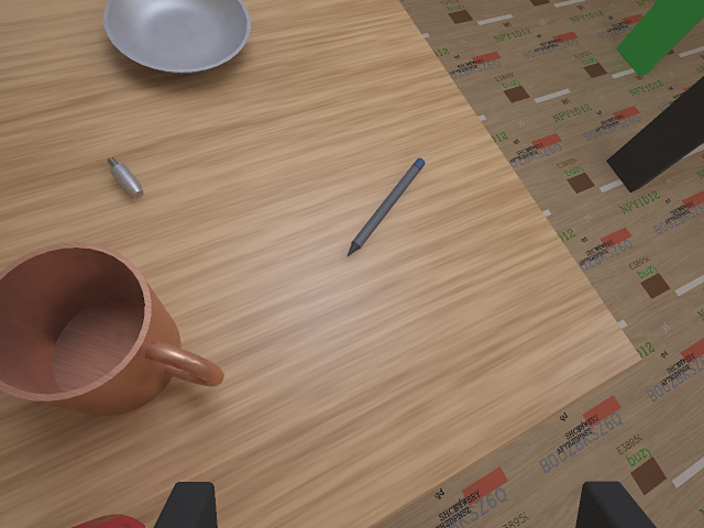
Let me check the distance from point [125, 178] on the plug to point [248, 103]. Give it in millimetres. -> 121 millimetres
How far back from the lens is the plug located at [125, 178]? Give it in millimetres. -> 325 millimetres
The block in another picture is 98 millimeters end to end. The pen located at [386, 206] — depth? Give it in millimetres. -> 358 millimetres
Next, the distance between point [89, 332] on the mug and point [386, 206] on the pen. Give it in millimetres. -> 226 millimetres
